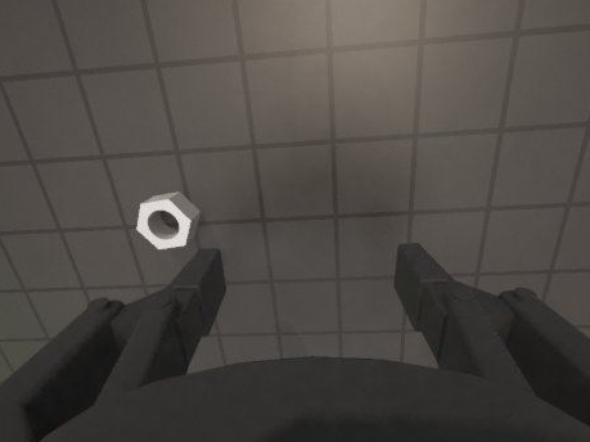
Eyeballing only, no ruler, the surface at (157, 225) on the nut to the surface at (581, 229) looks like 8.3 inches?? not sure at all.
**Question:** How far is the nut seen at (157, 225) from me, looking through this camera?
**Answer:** The nut seen at (157, 225) sits about 4.9 inches away.

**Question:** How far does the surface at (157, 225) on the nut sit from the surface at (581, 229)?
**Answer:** Close to 6.6 inches.

